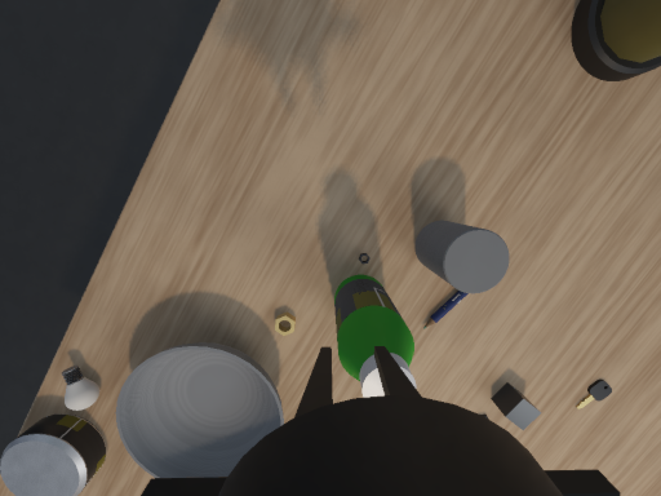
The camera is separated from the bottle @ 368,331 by 185 millimetres.
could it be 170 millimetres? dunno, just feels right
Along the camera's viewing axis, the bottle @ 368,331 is 185 millimetres out.
